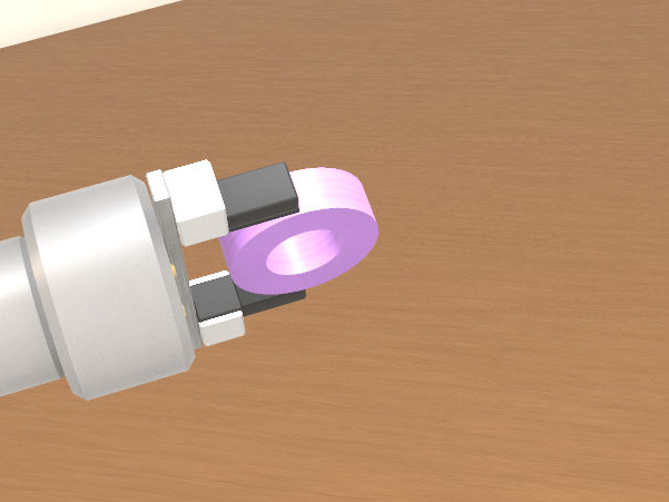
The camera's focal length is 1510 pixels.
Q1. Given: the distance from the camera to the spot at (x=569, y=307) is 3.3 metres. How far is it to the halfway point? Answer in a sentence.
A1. It works out to 1.65 metres.

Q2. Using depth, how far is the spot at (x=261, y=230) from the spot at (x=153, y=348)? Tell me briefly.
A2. 0.081 metres

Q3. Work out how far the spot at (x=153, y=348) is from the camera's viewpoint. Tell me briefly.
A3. 0.759 metres from the camera.

